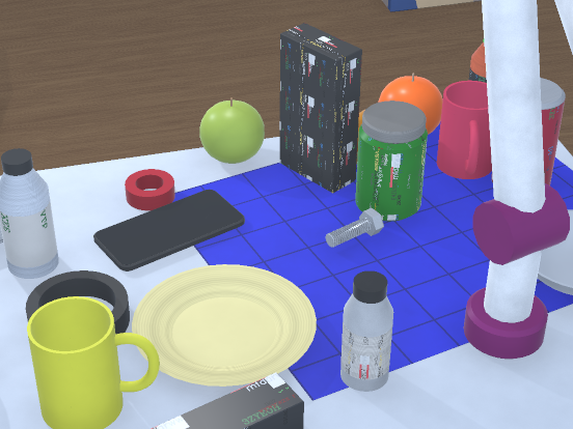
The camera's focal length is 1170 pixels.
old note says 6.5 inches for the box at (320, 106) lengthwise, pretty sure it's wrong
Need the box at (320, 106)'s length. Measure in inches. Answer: about 7 inches
